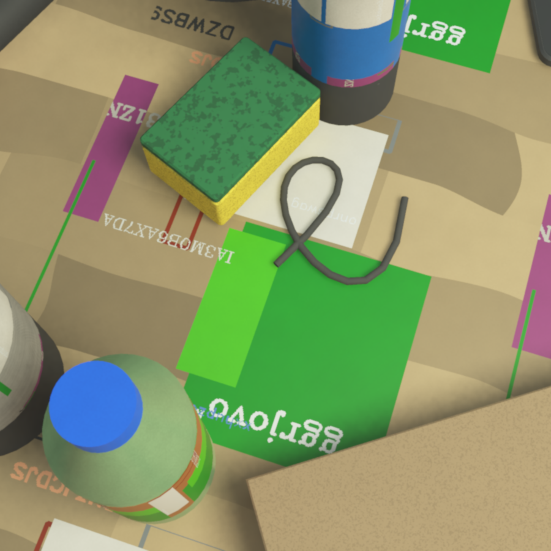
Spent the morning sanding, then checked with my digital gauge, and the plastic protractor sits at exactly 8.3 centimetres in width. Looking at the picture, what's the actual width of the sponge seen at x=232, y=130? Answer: around 6.3 centimetres
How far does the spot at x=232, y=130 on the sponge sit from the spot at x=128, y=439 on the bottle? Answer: around 20.3 centimetres
